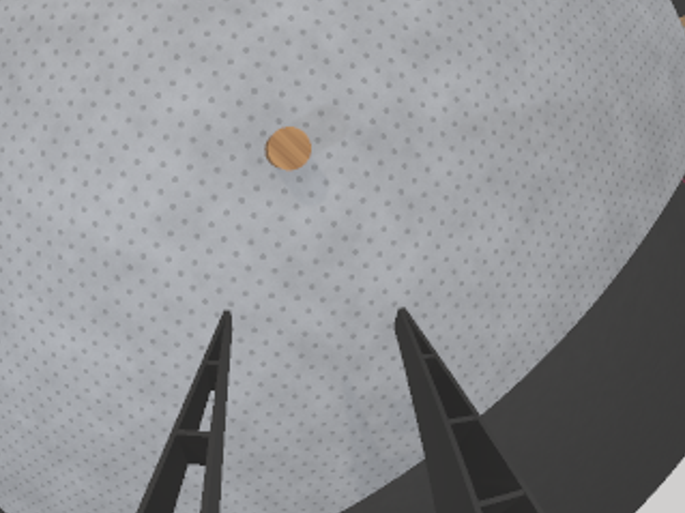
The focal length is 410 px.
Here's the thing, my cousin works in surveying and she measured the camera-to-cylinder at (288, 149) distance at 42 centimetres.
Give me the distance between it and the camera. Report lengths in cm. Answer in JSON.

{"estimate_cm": 42}

